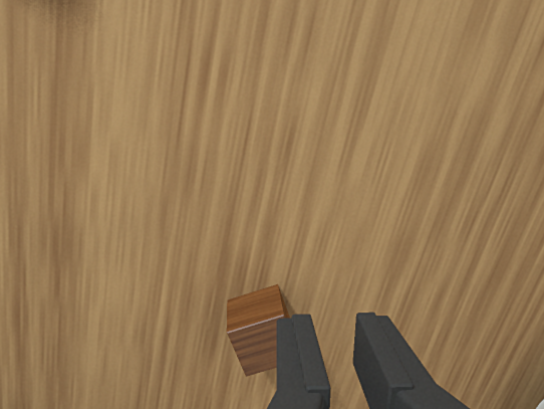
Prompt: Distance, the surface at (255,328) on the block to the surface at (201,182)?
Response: Approximately 7.2 cm

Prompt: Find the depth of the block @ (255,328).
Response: Approximately 19.2 cm

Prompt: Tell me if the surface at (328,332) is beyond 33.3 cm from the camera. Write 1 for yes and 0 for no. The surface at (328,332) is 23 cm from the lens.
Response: 0

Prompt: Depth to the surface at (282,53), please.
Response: Approximately 17.9 cm

